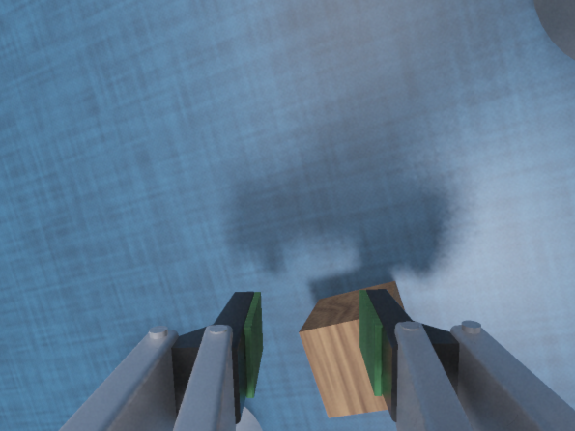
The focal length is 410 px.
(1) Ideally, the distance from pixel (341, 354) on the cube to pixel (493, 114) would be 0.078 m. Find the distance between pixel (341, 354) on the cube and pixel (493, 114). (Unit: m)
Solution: 0.105
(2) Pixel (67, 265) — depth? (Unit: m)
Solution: 0.224
